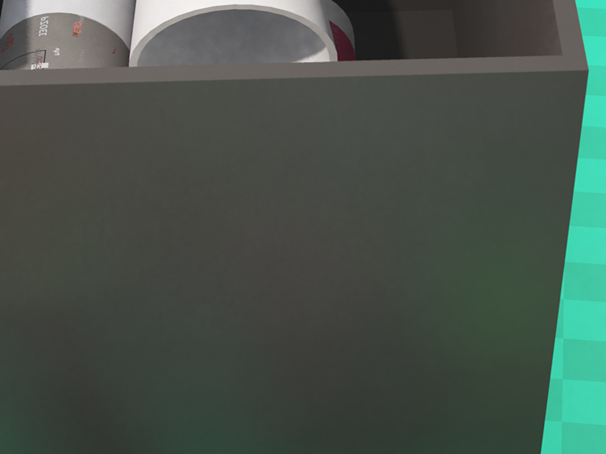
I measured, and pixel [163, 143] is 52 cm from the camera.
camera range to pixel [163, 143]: 52 cm.
